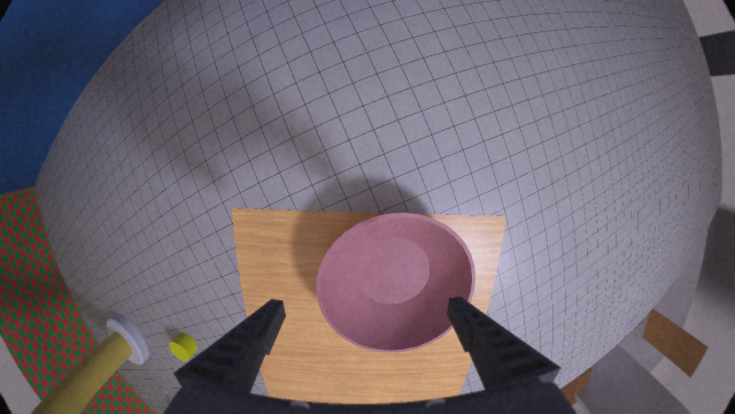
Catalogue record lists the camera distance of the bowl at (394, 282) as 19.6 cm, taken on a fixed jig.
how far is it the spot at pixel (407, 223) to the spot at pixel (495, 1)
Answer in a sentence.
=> I get 21.2 cm.
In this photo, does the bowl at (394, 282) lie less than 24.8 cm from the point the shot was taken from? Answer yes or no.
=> Yes.
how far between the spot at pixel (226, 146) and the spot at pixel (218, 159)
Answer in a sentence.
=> It comes to 1.3 cm.
